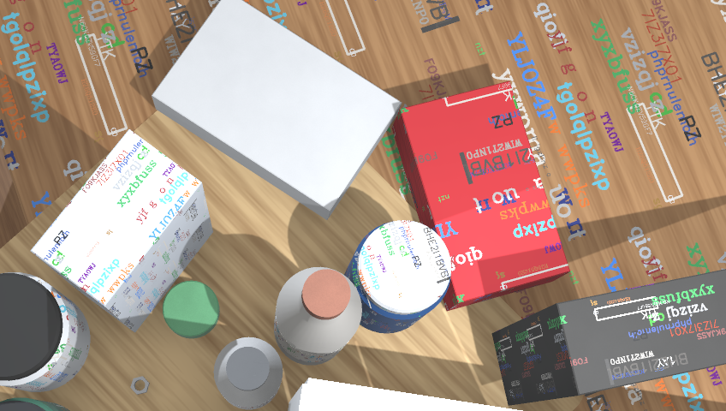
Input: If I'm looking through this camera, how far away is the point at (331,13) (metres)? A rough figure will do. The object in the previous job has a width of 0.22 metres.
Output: 1.01
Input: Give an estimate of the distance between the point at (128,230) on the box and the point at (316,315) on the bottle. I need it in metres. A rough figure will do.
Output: 0.14
